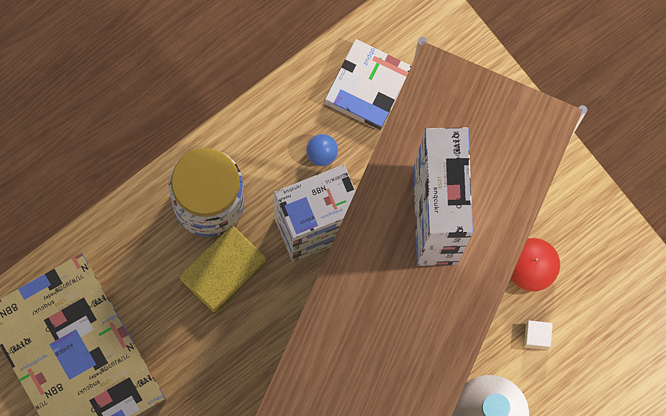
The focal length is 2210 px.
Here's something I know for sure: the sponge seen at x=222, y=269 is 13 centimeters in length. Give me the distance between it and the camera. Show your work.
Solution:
Real size = 13.0 cm, as given
Edges: (196, 296), (250, 242)
Size in pixels = sqrt((250 - 196)^2 + (296 - 242)^2) = 76 px
Distance = focal length * real size / size in pixels = 2210 * 13.0 / 76 = 378.0 cm
